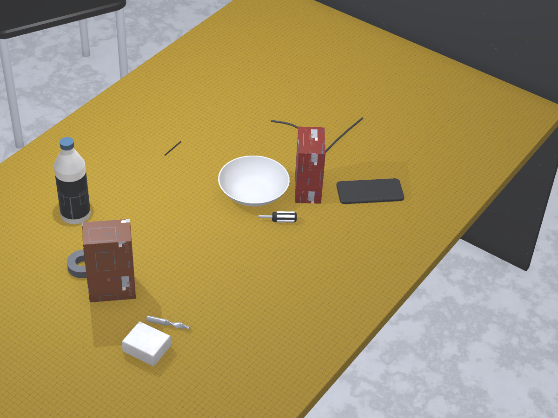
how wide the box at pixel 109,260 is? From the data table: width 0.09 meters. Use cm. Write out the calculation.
True span ≈ 9.0 cm (your figure)
There's nothing to calculate: the width is 9.0 cm.
